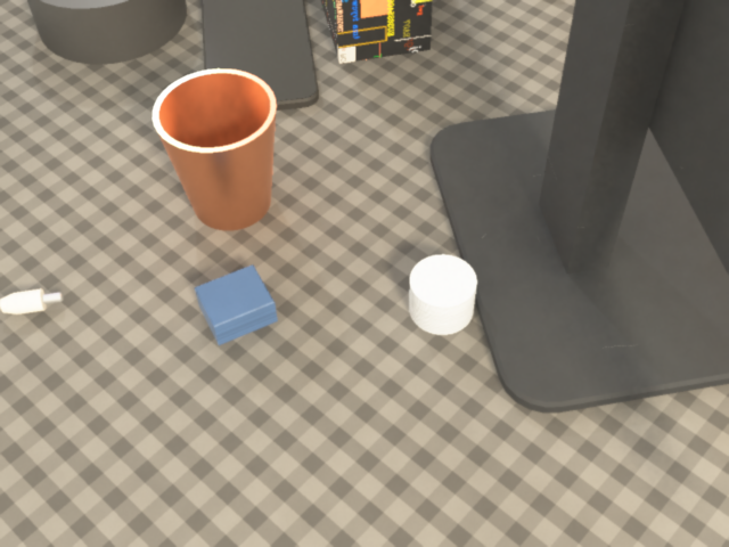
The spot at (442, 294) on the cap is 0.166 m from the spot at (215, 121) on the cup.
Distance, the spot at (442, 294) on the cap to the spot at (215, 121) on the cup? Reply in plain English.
I get 0.166 m.
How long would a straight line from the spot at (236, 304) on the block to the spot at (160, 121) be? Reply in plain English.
I get 0.104 m.
